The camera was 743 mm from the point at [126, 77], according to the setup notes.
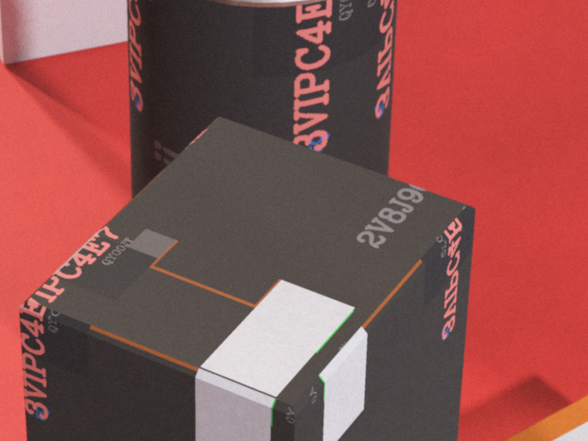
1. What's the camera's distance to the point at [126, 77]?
It's 743 mm.
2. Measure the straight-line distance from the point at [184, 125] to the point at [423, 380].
It comes to 196 mm.
